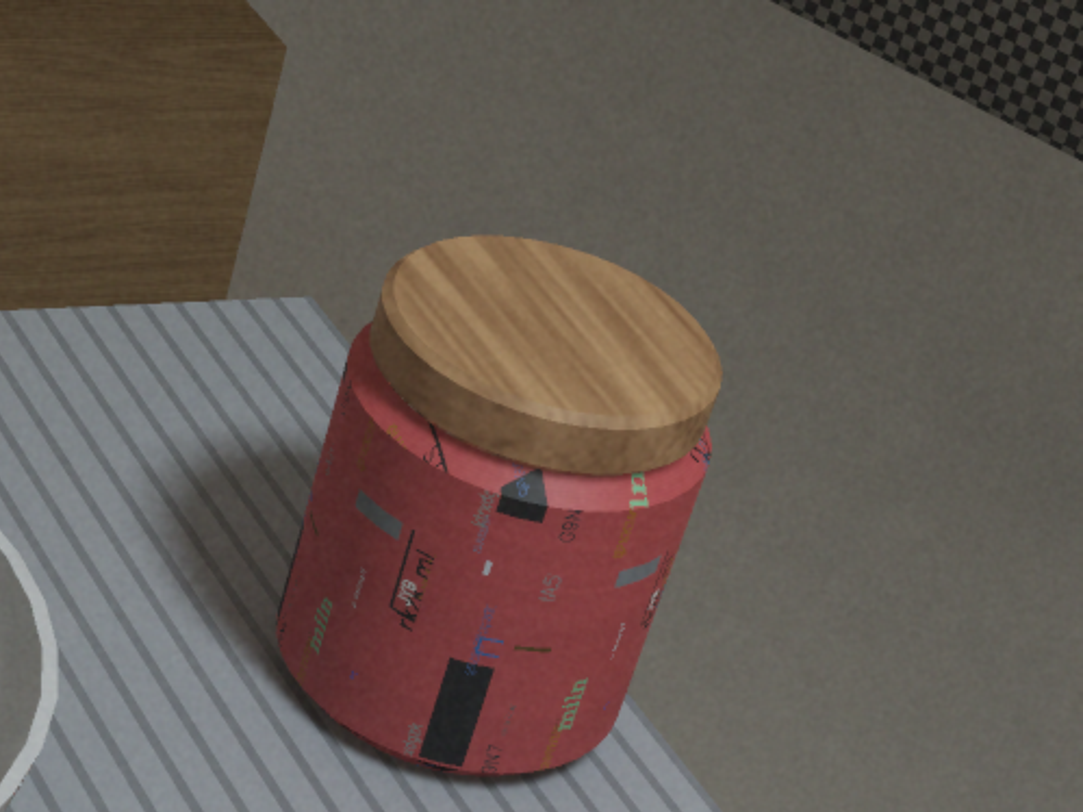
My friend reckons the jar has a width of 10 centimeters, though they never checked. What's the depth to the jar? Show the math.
Actual span ≈ 7.8 cm
Edges: (323, 449), (671, 565)
Apparent span = √((671 − 323)² + (565 − 449)²) = 367 px
Focal length ≈ 2910 px
Depth = focal length × actual span ÷ apparent span = 2910 × 7.8 ÷ 367 = 61.8 cm
